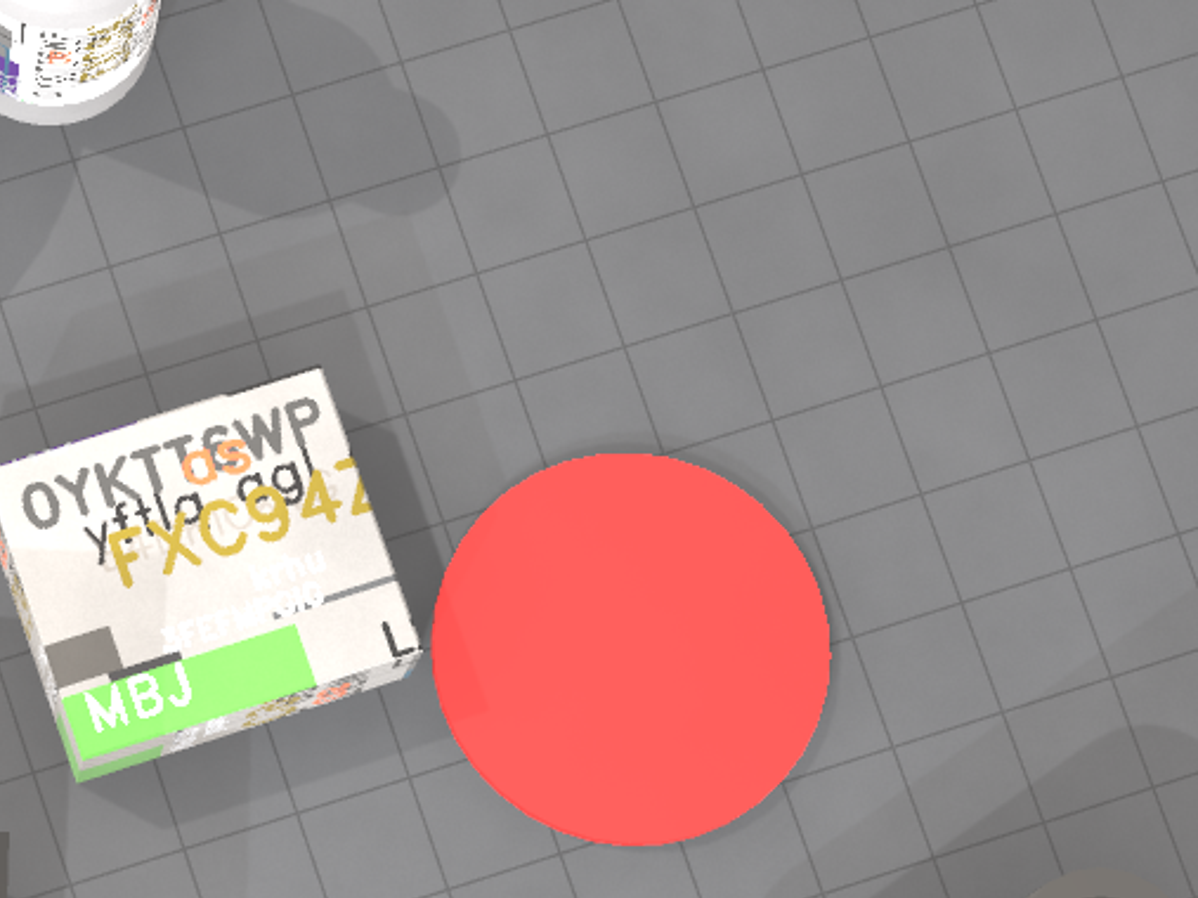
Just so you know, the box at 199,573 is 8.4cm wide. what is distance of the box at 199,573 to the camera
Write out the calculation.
Real size = 8.4 cm (your figure)
Edge pixels: (24, 628), (374, 515)
Apparent size = sqrt((374 - 24)^2 + (628 - 515)^2) = 368 px
Focal length: about 4610 px
Depth = focal length * real size / apparent size = 4610 * 8.4 / 368 = 105.2 cm
